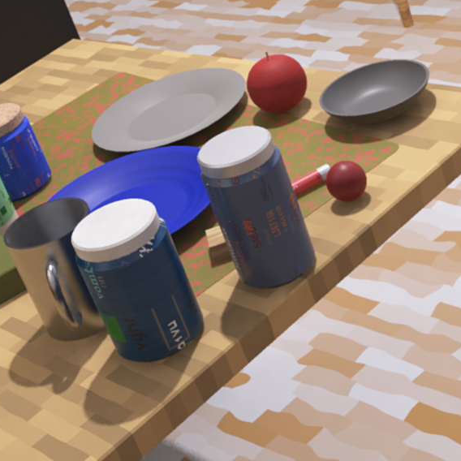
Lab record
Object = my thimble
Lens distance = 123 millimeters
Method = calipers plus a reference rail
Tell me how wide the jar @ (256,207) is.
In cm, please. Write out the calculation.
Distance from the camera ≈ 110.0 cm
Opposite edges: (217, 221), (295, 194)
Apparent size = sqrt((295 - 217)^2 + (221 - 194)^2) = 83 px
Focal length ≈ 1250 px
Actual size = distance from the camera * apparent size / focal length = 110.0 * 83 / 1250 = 7.3 cm
